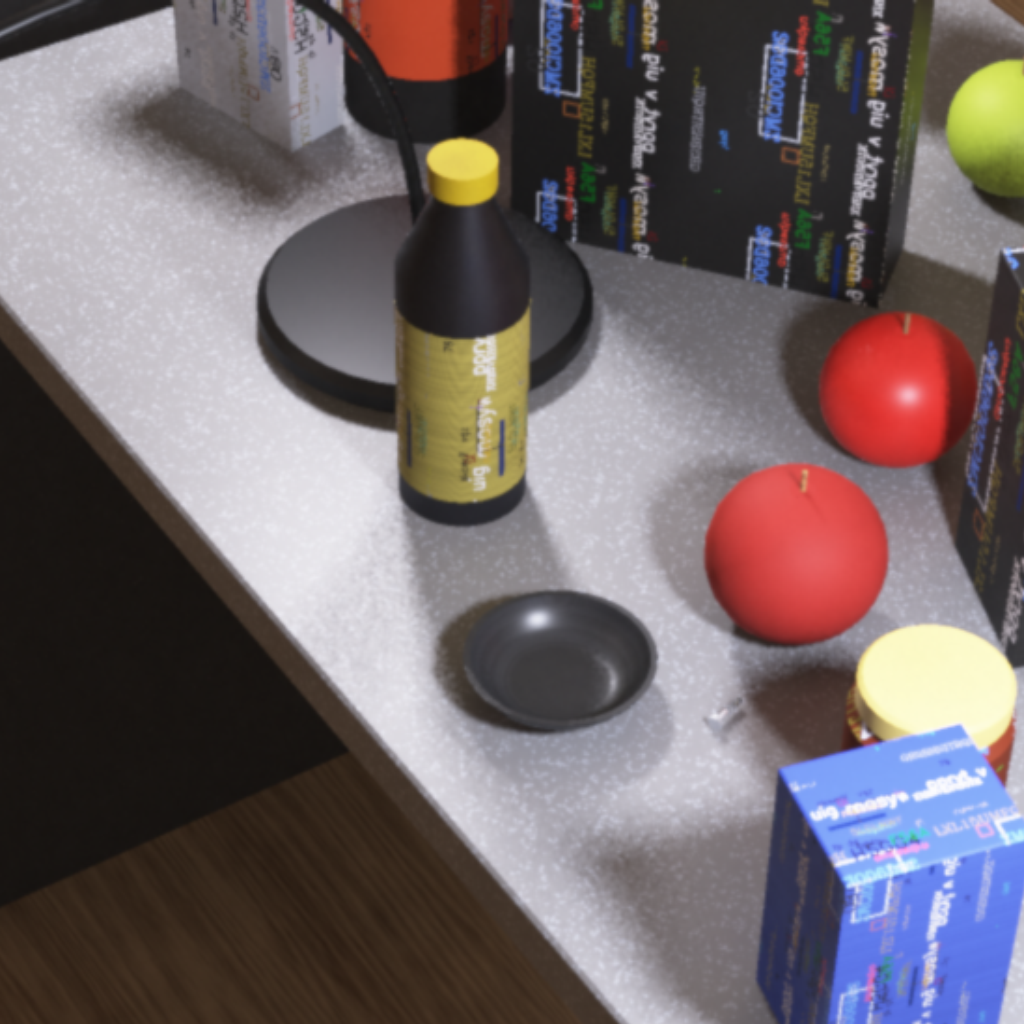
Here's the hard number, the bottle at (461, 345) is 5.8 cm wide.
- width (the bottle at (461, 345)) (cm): 5.8
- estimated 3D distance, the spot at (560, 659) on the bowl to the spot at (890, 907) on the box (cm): 27.6
